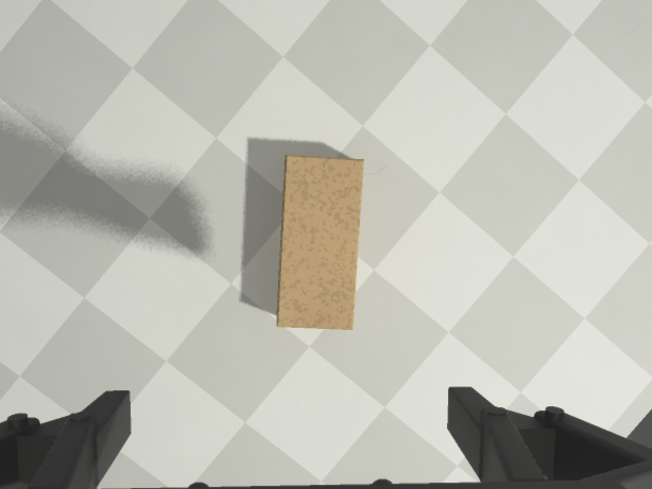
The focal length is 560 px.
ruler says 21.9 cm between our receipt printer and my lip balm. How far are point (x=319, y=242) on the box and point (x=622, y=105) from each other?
Roughly 16.5 cm

